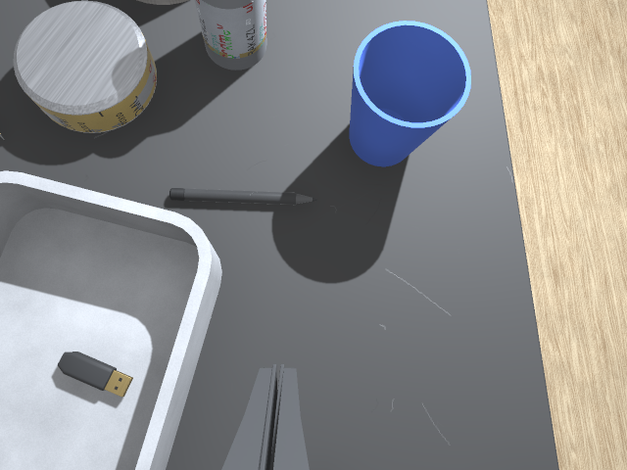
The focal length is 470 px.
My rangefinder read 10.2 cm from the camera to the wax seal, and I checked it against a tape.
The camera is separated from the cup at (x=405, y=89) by 32.6 cm.
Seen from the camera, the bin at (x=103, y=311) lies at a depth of 30.2 cm.
